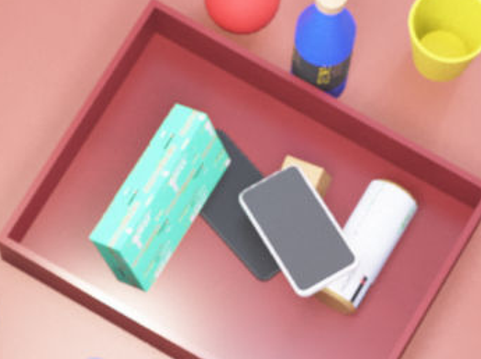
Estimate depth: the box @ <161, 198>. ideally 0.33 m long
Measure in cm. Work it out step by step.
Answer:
Real size: about 17.8 cm
Endpoints: (113, 272), (210, 122)
Apparent size = sqrt((210 - 113)^2 + (272 - 122)^2) = 179 px
Focal length: about 2330 px
Distance from the camera = focal length * real size / apparent size = 2330 * 17.8 / 179 = 231.7 cm
